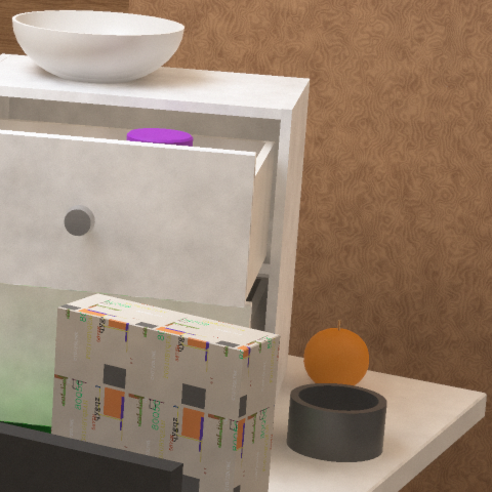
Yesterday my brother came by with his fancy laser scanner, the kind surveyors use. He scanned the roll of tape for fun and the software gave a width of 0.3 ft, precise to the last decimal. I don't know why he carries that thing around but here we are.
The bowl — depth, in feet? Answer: around 6.6 ft
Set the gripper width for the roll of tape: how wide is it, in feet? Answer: 0.3 ft
